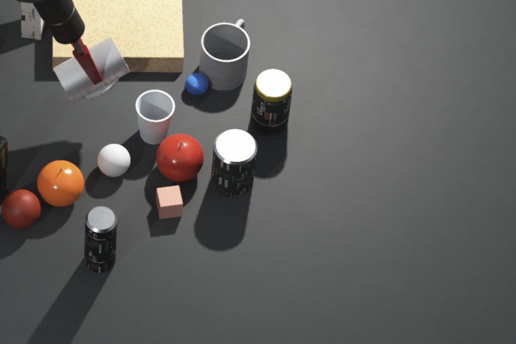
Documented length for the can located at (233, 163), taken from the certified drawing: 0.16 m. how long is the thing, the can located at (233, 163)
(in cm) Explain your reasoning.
Physical size = 16.0 cm (as stated)
So the length is 16.0 cm.
